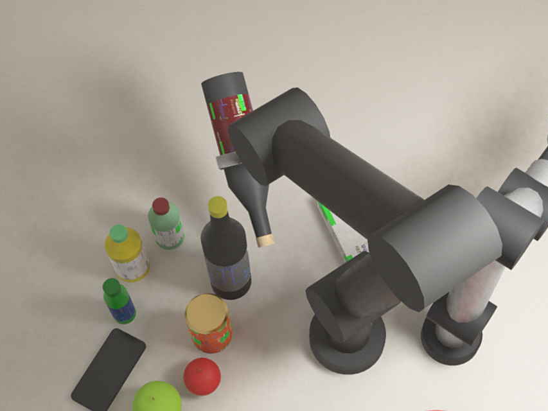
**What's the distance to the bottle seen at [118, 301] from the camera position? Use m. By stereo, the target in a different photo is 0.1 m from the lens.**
1.5

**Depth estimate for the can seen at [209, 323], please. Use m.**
1.47

